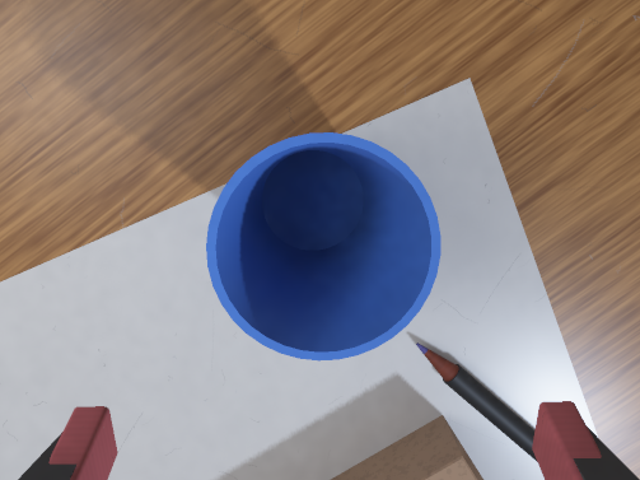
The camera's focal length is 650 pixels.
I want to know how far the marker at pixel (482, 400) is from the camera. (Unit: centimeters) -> 31.5
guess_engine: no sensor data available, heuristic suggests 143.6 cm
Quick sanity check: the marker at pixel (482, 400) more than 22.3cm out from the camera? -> yes
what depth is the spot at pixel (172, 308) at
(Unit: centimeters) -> 30.8
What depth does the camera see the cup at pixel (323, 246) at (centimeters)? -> 30.1
